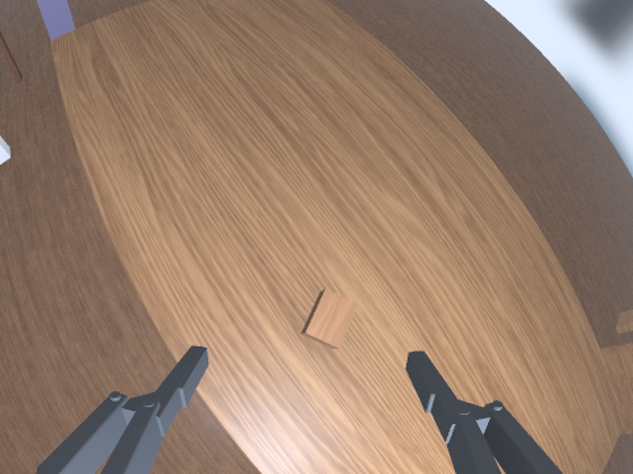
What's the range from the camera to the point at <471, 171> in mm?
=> ~564 millimeters
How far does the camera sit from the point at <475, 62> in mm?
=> ~2102 millimeters
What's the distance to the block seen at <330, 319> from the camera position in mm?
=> ~369 millimeters
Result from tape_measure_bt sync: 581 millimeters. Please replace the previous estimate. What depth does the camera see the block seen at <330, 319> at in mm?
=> 581 millimeters
